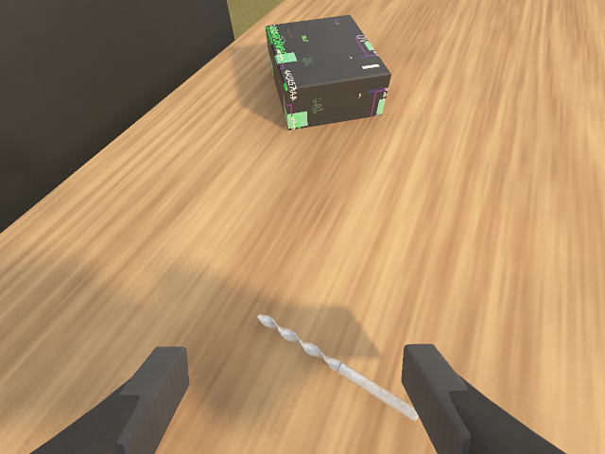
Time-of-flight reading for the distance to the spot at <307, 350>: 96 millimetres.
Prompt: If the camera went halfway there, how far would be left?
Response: 48 millimetres.

